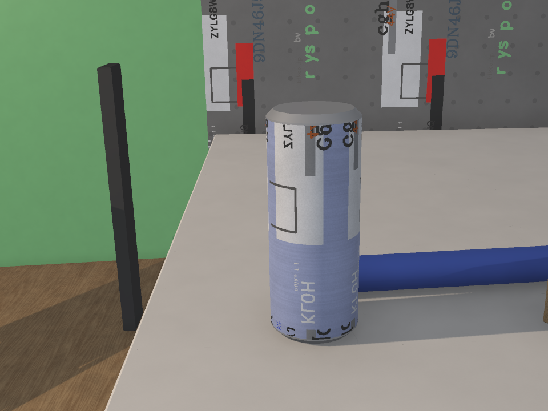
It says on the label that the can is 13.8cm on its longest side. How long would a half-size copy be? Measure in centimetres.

6.9cm

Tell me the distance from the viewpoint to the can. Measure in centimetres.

Approx. 35.5cm

